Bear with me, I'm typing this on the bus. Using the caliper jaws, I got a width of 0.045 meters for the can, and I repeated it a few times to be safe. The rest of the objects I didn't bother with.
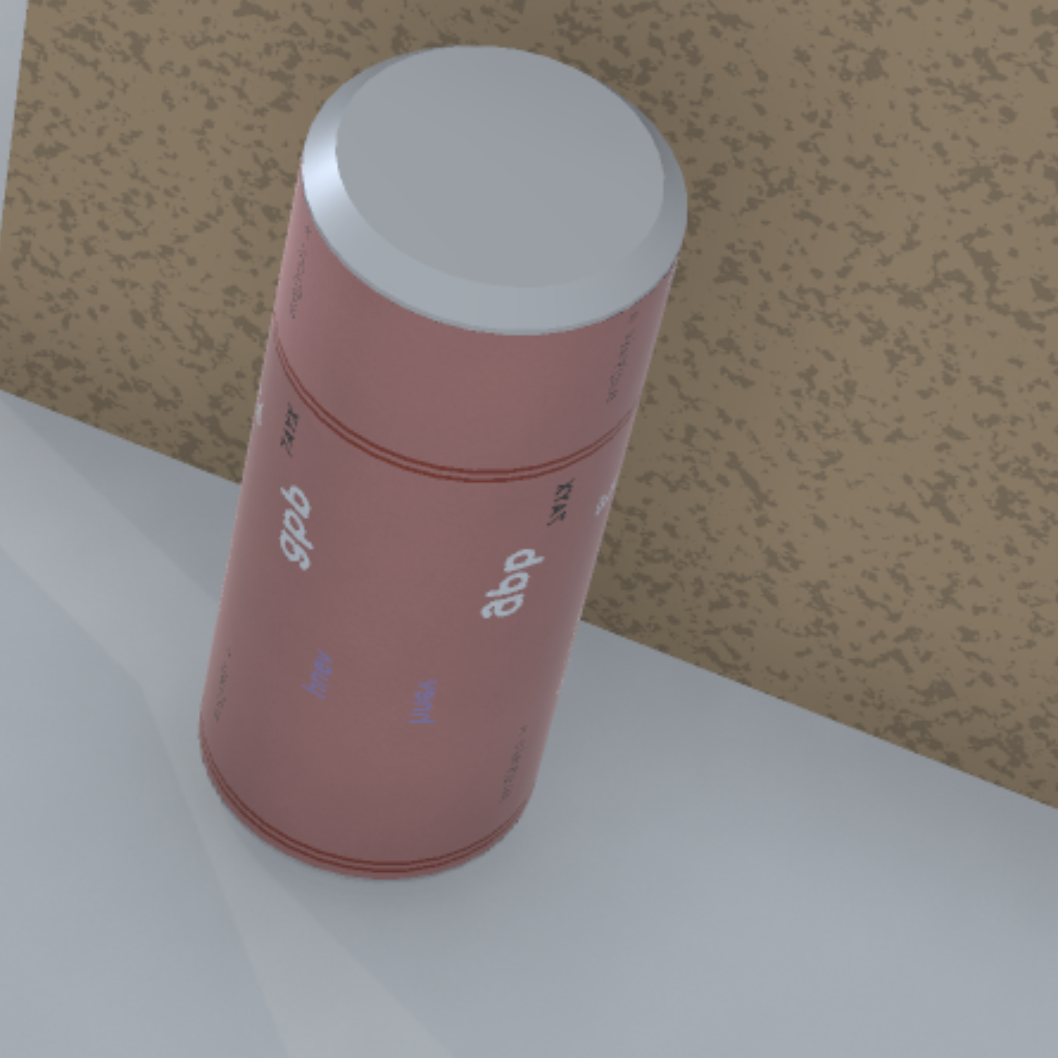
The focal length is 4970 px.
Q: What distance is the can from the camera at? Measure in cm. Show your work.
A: Physical span = 4.5 cm, as given
Edge pixels: (255, 416), (606, 511)
Span in pixels = sqrt((606 - 255)**2 + (511 - 416)**2) = 364 px
Depth = focal length * physical span / span in pixels = 4970 * 4.5 / 364 = 61.4 cm
